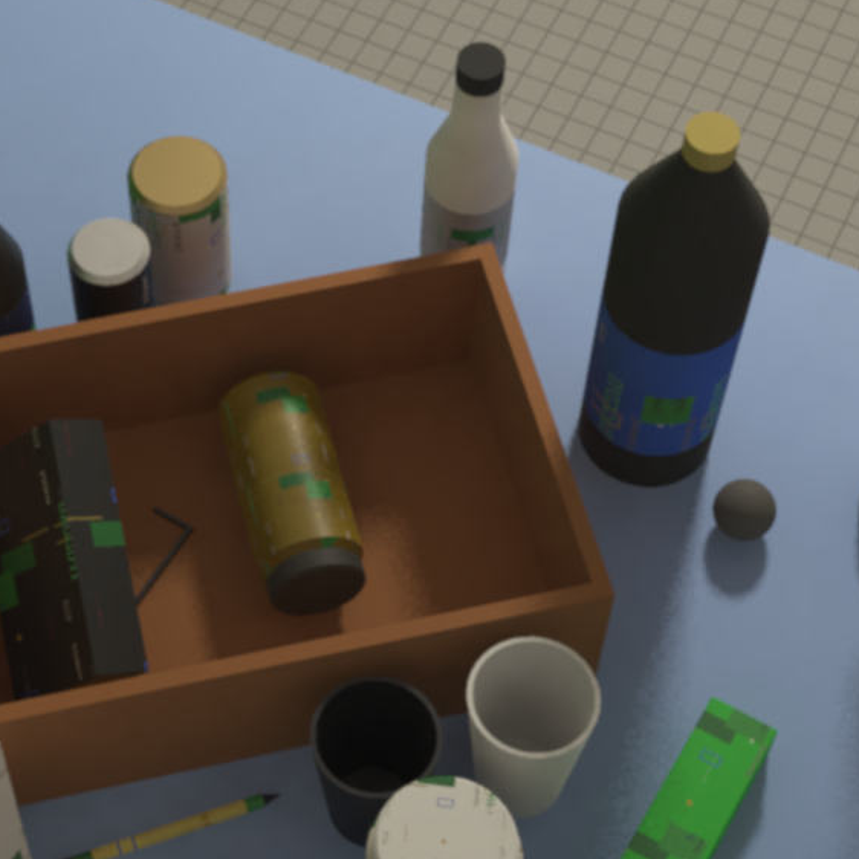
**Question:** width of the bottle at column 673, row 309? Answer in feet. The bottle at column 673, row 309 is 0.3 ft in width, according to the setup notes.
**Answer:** 0.3

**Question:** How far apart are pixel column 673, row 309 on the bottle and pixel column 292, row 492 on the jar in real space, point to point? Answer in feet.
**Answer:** 0.9

